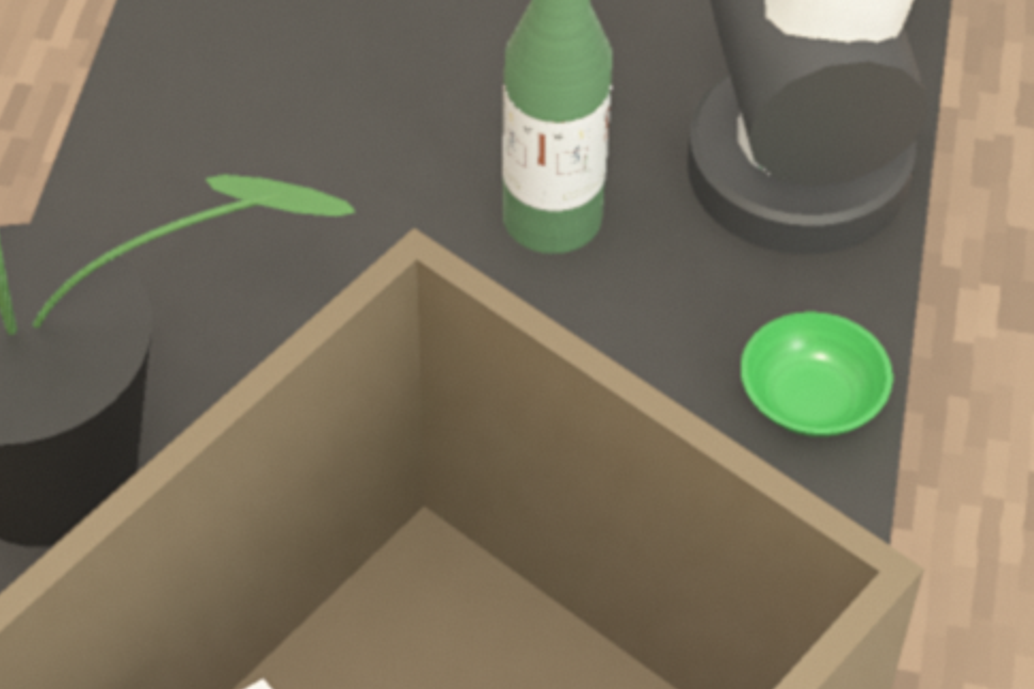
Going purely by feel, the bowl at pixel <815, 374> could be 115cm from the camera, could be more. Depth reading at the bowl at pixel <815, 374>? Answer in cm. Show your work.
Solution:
Physical size ≈ 8.3 cm
Endpoints: (742, 375), (890, 375)
Apparent size = 890 - 742 = 148 px
Focal length ≈ 2490 px
Depth = focal length · physical size / apparent size = 2490 · 8.3 / 148 = 139.6 cm
